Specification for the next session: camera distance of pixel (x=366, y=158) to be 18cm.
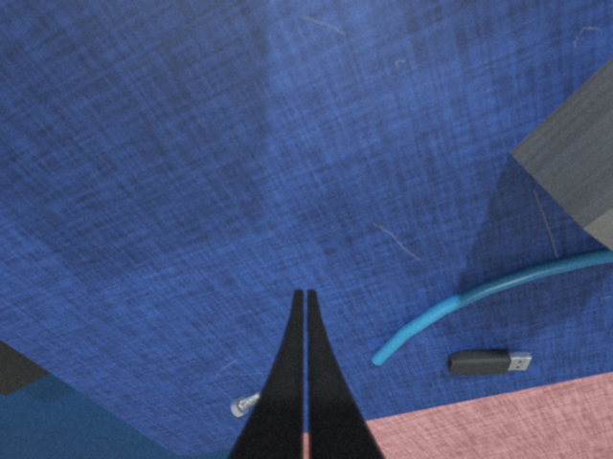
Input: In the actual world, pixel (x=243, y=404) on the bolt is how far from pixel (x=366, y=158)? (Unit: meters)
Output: Roughly 0.187 m
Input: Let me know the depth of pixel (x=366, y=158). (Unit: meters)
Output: Roughly 0.146 m
